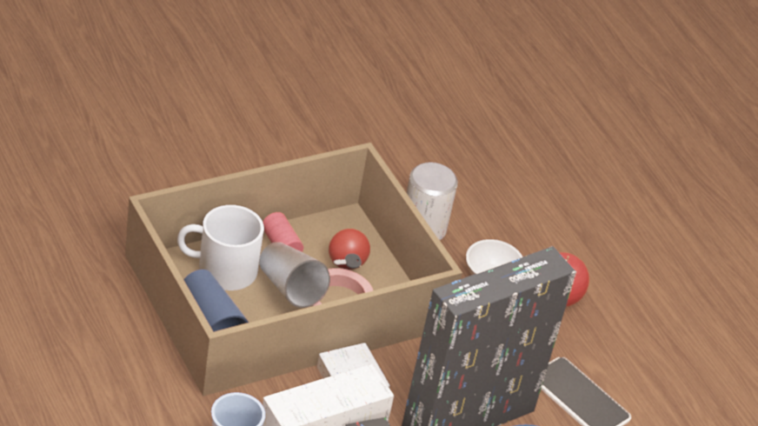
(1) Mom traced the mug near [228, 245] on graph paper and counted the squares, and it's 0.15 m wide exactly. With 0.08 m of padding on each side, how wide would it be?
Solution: 0.31 m
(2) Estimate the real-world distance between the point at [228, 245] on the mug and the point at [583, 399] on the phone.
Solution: Roughly 0.75 m
